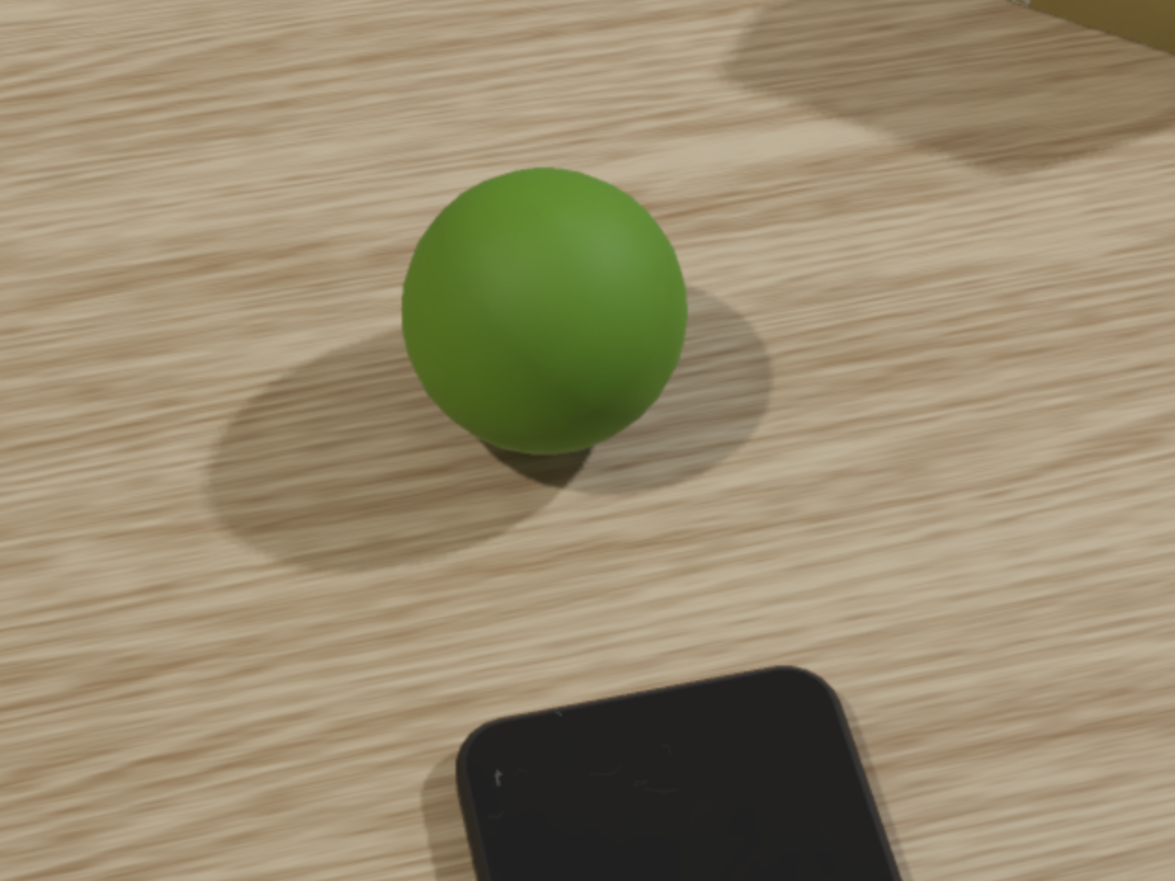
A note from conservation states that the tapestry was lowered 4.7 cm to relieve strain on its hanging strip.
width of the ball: 5.5 cm.
